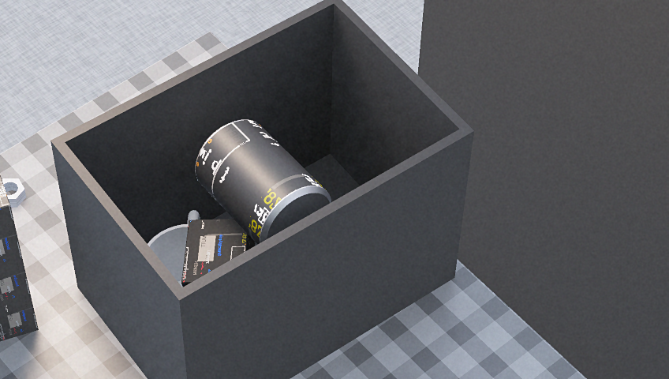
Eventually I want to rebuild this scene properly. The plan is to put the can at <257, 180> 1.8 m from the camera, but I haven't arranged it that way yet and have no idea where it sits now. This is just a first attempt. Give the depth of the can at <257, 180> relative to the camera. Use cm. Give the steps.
True span ≈ 7.2 cm
Opposite edges: (228, 211), (287, 152)
Apparent span = √((287 − 228)² + (211 − 152)²) = 83 px
Focal length ≈ 1650 px
Depth = focal length × true span / apparent span = 1650 × 7.2 / 83 = 143.1 cm
